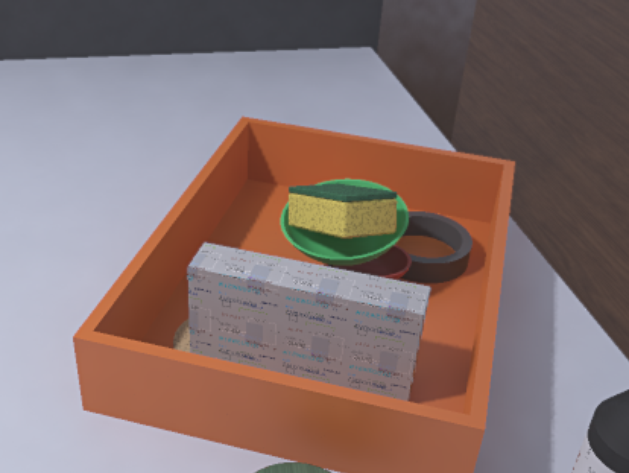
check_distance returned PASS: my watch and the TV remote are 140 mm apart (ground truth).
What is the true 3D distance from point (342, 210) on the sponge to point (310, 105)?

471 mm

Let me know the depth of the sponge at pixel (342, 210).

696 mm

